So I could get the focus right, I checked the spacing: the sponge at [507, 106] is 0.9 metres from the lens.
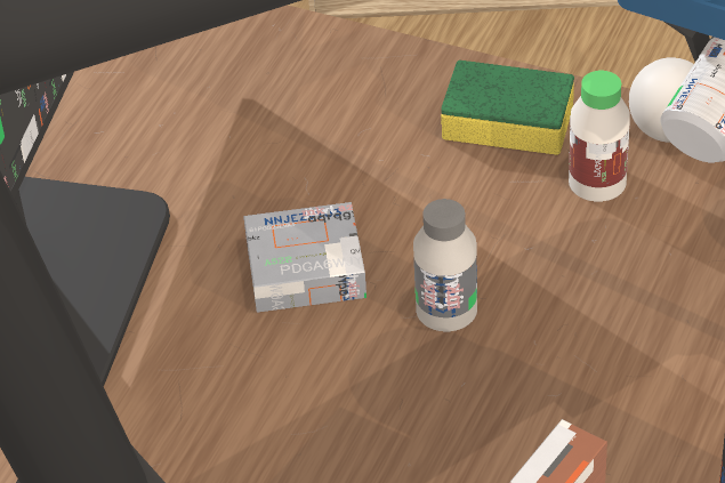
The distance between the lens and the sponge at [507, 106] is 0.9 metres.
